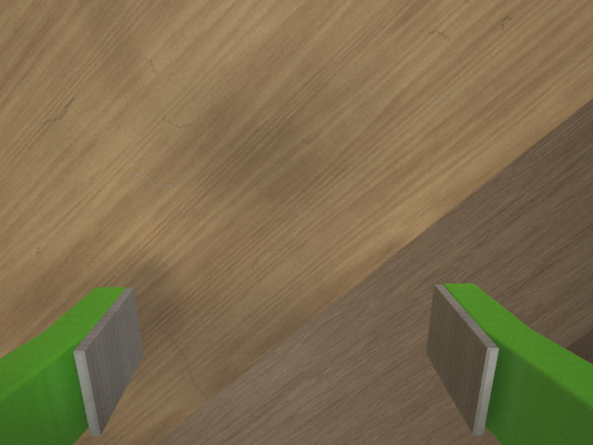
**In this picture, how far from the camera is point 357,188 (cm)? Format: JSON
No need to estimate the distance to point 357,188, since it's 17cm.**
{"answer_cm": 17}

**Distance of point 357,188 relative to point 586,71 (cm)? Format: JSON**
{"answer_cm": 10.3}

